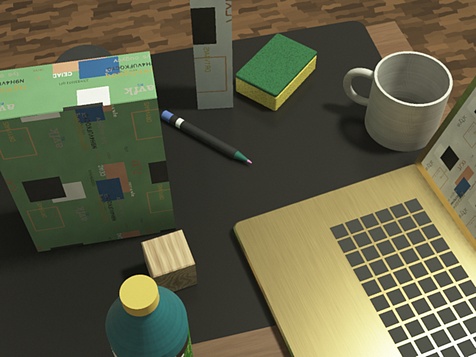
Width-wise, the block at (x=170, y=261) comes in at 5 cm.
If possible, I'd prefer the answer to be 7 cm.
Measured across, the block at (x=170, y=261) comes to 5 cm.
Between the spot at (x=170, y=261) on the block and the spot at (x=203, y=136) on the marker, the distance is 20 cm.
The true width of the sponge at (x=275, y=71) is 7 cm.
